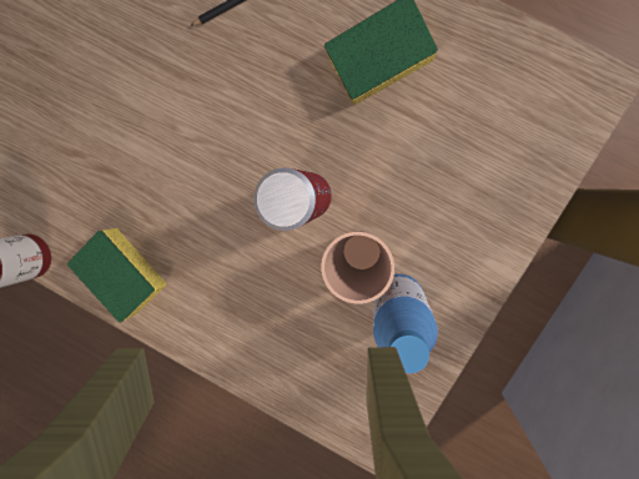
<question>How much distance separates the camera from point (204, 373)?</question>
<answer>approx. 0.533 m</answer>
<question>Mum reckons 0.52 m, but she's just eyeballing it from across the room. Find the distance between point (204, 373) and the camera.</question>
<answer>approx. 0.533 m</answer>
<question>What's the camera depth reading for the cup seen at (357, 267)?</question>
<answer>approx. 0.485 m</answer>
